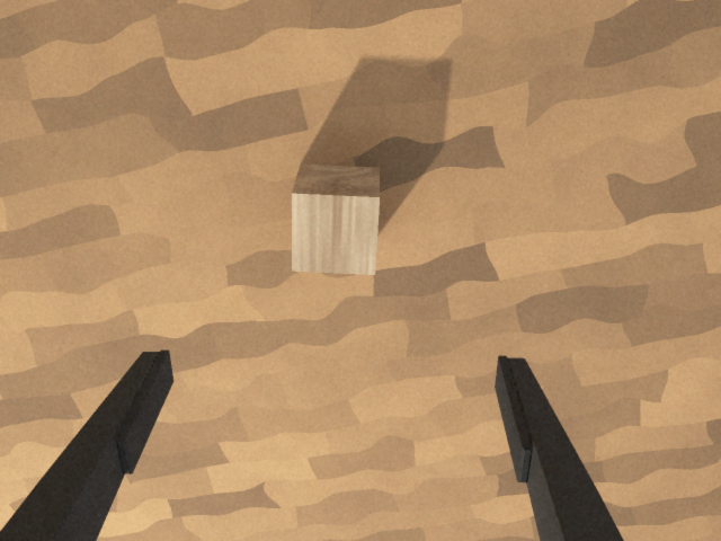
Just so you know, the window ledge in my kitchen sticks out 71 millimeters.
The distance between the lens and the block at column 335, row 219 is 225 millimeters.
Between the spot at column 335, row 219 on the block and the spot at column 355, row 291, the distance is 52 millimeters.
